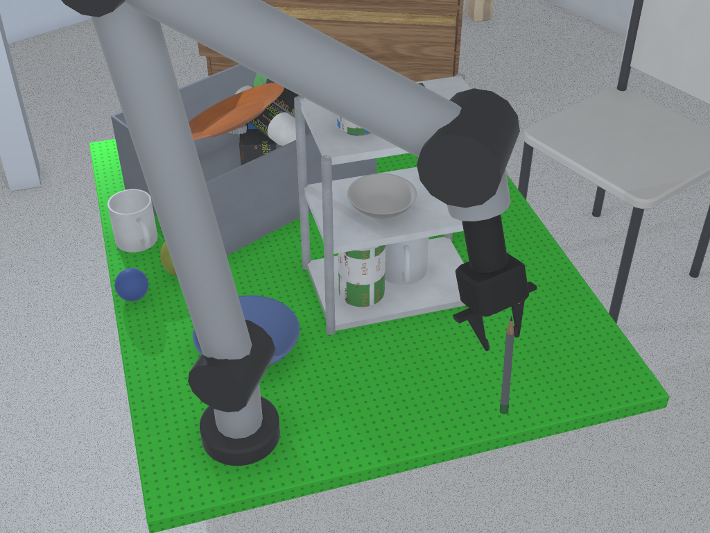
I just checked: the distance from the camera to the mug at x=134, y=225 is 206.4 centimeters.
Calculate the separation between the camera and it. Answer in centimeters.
206.4 cm.
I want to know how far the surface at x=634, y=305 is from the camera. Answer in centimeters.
Approximately 334 cm.
